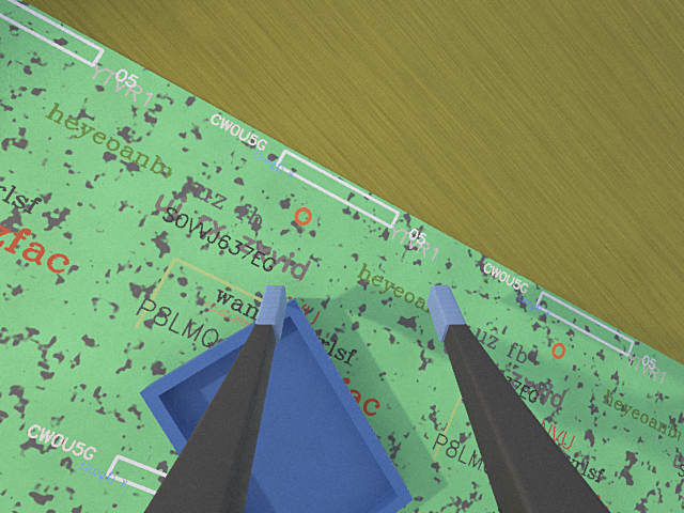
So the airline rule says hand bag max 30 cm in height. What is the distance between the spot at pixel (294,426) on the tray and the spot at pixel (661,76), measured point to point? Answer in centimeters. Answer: Roughly 31.7 cm.
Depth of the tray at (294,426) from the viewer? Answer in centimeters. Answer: Roughly 15 cm.
